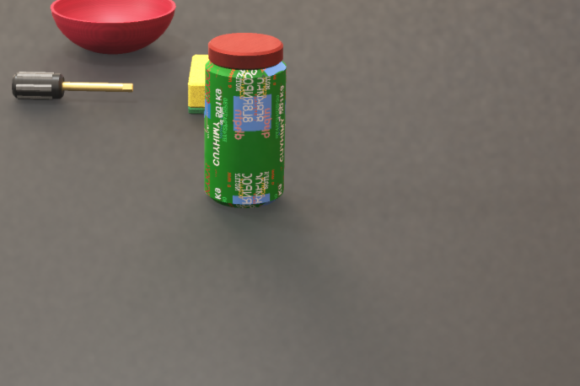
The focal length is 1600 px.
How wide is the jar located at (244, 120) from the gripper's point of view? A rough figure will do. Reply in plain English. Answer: That'd be about 7 cm.
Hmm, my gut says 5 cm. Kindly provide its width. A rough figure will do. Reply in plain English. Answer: 7 cm or so.
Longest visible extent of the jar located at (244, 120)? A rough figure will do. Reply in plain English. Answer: About 15 cm.
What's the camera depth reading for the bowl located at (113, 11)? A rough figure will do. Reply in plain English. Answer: 184 cm or so.
